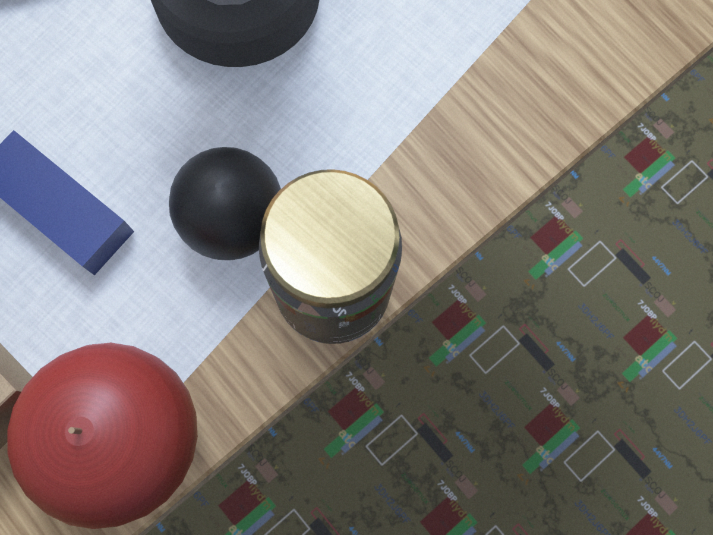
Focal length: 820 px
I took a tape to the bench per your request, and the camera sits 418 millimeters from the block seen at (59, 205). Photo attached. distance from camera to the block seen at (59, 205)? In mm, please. 418 millimeters
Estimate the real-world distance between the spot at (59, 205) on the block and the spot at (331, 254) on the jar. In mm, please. roughly 172 millimeters
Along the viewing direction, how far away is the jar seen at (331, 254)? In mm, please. roughly 325 millimeters
